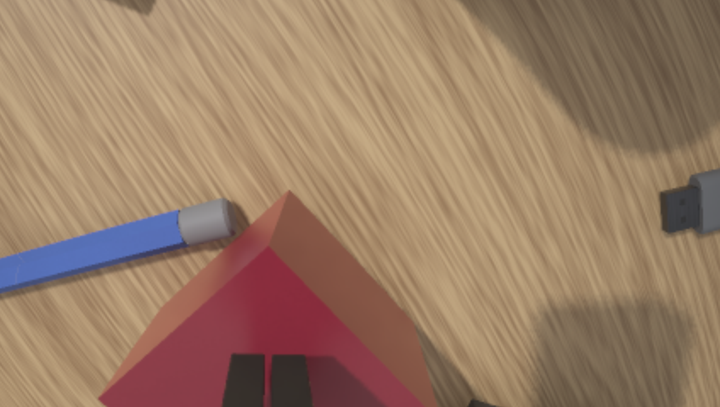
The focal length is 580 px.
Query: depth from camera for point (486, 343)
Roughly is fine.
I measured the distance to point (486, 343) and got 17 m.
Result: I think there's been a mix-up: it looks like 17 centimeters, not 17 m.
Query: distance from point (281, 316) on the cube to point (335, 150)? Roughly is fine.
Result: 6 centimeters
